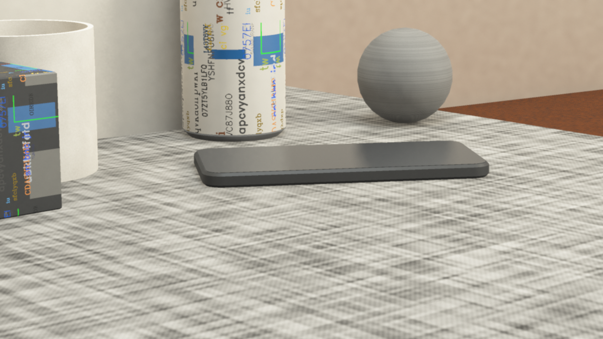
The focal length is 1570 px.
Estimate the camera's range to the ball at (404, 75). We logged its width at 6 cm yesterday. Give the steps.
Physical size ≈ 6.0 cm (your figure)
Edges: (357, 75), (452, 75)
Size in pixels = 452 - 357 = 95 px
Distance from the camera = focal length * physical size / size in pixels = 1570 * 6.0 / 95 = 99.2 cm
